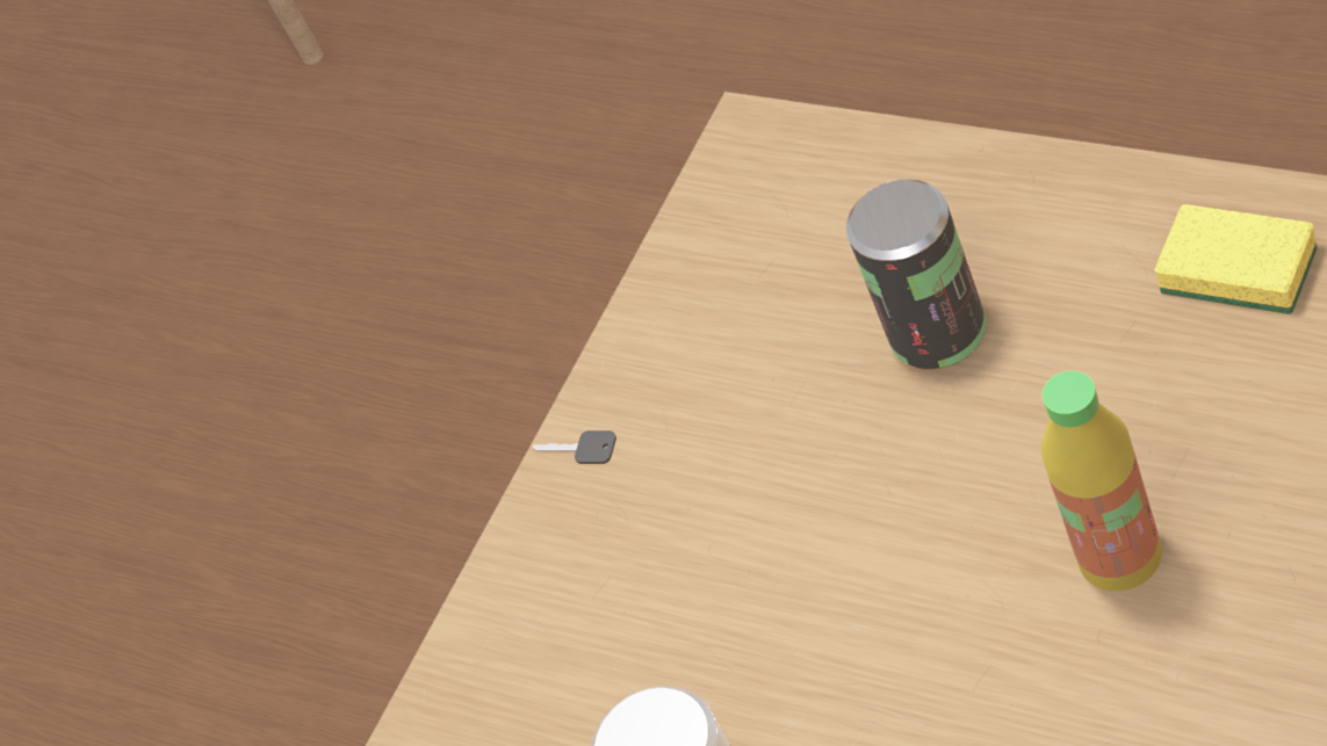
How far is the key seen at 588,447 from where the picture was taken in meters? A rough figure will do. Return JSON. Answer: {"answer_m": 1.8}
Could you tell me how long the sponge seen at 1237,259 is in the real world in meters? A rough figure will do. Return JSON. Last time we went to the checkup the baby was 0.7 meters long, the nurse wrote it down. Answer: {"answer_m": 0.1}
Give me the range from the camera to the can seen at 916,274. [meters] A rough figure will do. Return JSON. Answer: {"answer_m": 1.7}
